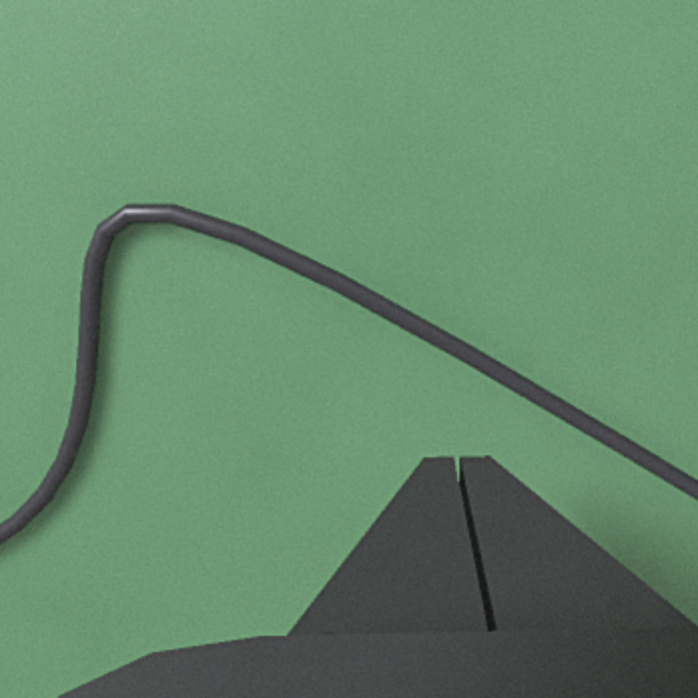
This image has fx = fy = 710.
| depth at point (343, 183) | 6.5 inches |
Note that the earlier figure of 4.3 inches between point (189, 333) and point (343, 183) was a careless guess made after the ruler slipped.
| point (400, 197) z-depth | 6.5 inches |
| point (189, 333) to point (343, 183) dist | 2.1 inches |
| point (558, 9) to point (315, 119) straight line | 2.3 inches |
